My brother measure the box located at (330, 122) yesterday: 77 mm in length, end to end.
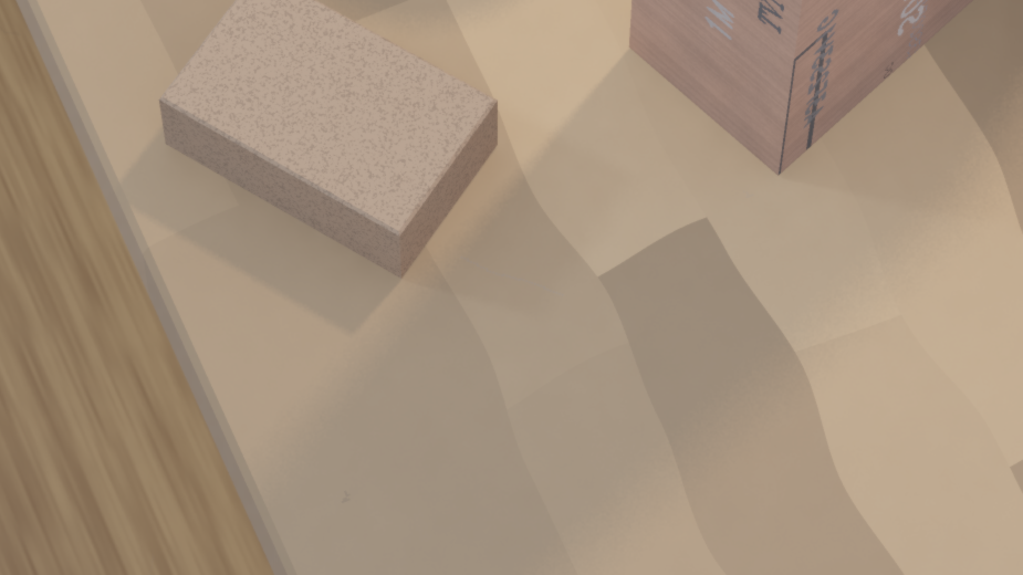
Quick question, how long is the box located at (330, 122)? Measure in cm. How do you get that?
Actual size ≈ 7.7 cm (from the question)
So the length is 7.7 cm.
